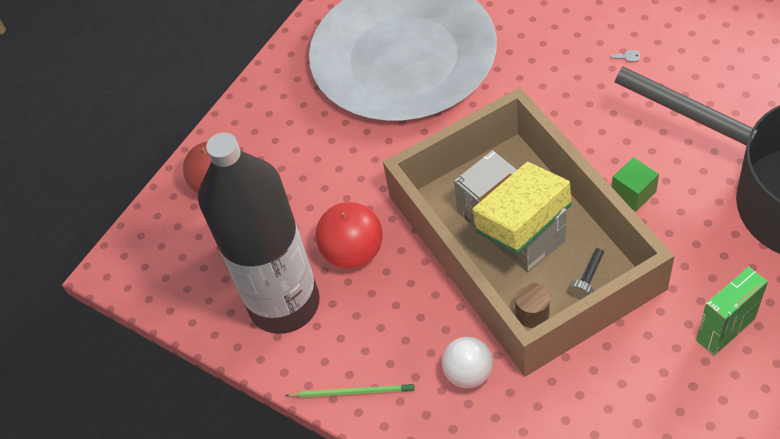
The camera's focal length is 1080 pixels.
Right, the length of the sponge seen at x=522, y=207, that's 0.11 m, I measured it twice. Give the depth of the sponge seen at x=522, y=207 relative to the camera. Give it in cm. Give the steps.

Real size = 11.0 cm (given)
Edge pixels: (487, 238), (557, 175)
Size in the image = sqrt((557 - 487)^2 + (238 - 175)^2) = 94 px
Distance = focal length * real size / size in the image = 1080 * 11.0 / 94 = 126.4 cm
